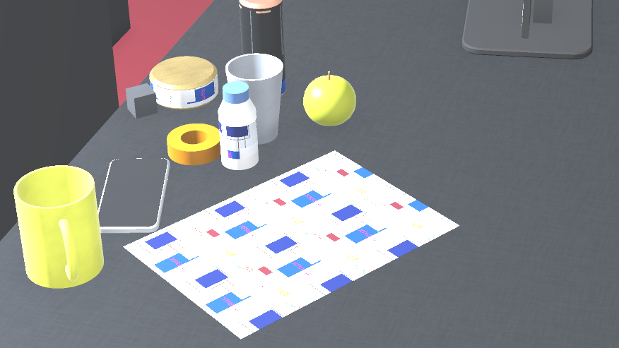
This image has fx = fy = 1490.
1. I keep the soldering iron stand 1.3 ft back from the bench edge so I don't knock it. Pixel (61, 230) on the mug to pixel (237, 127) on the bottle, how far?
1 ft.
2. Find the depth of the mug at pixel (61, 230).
4.9 ft.
